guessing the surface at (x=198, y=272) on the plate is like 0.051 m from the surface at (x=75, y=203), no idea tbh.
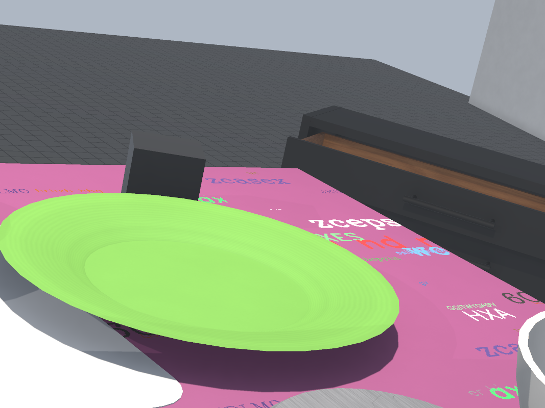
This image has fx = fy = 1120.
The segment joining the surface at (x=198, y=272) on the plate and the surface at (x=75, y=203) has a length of 0.07 m.
